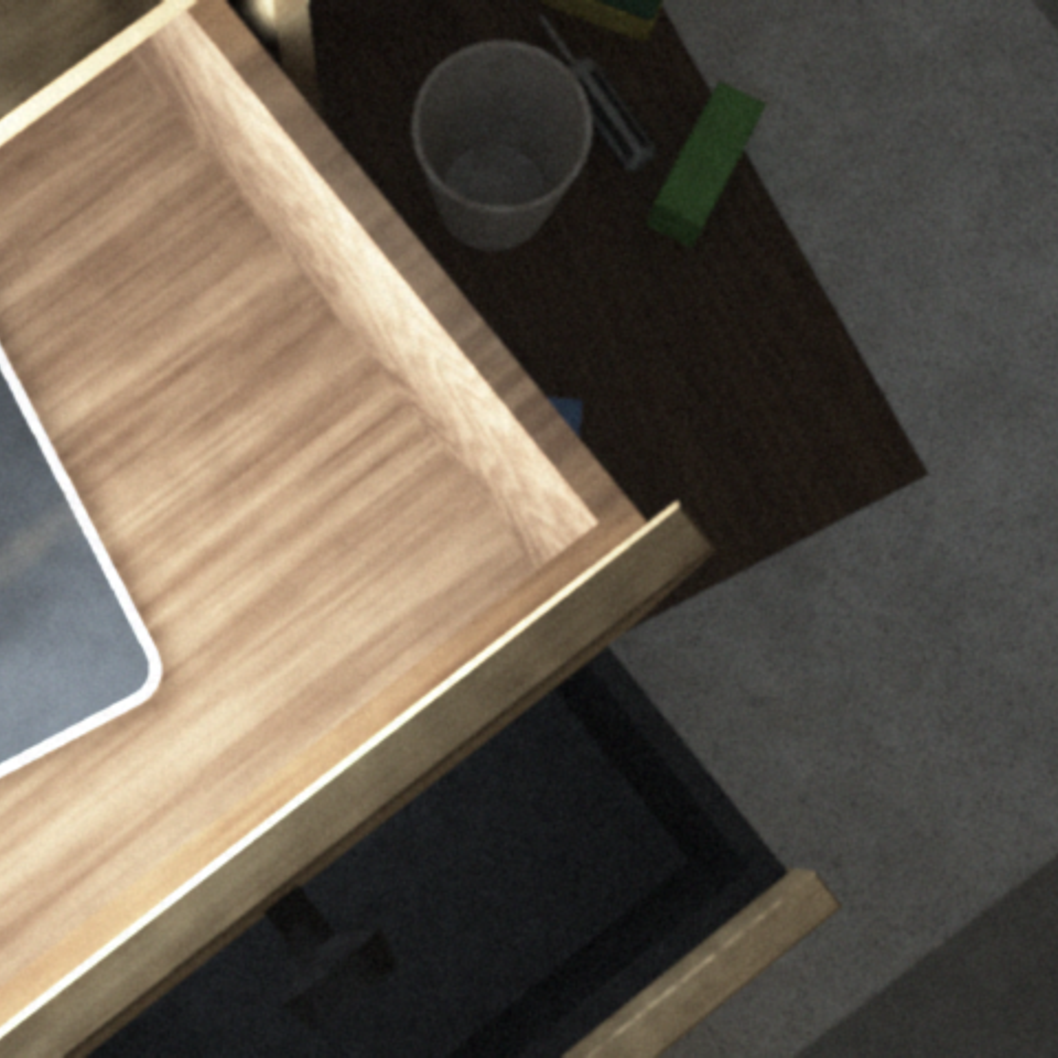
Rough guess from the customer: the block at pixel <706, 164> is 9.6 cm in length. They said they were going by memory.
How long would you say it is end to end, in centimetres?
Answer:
8.4
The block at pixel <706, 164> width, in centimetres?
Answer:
2.8
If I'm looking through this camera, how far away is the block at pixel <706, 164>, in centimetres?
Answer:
100.5
